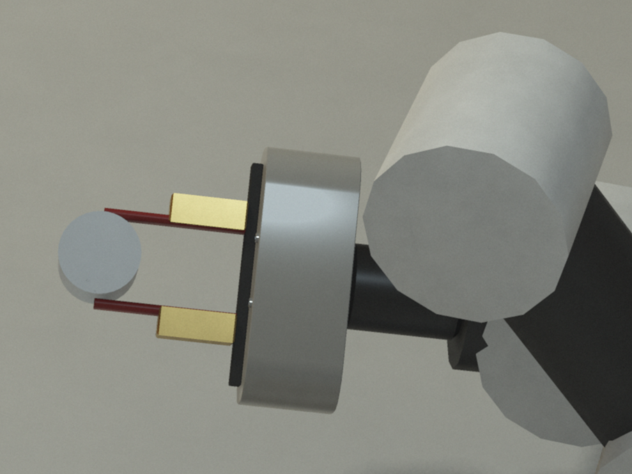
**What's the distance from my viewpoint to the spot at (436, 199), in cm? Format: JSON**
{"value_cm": 112.5}

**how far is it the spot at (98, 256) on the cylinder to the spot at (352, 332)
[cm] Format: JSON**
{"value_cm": 25.8}

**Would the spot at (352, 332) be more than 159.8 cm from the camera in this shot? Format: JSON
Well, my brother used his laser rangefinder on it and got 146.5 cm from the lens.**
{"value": false}

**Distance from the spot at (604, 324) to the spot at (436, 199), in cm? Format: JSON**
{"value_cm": 10.8}

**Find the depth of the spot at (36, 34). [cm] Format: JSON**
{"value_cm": 174.8}

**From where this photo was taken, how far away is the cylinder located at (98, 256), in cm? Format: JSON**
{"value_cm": 124.9}

